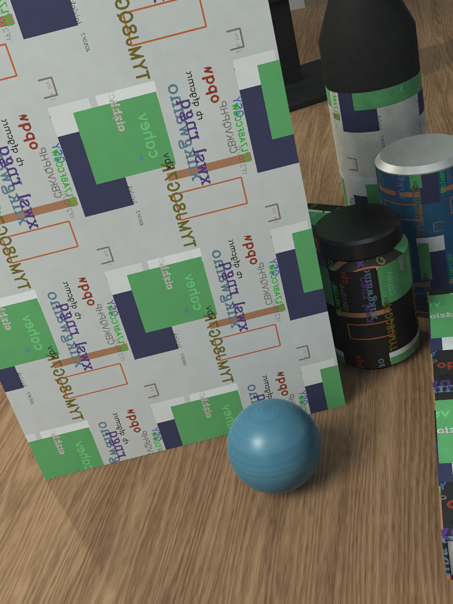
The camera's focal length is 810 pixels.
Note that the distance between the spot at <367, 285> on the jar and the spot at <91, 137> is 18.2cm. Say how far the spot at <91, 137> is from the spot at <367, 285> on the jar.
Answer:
I'll go with the given 18.2cm.
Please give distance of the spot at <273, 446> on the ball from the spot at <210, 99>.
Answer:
Straight line: 17.3cm.
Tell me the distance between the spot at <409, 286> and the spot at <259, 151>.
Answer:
14.3cm
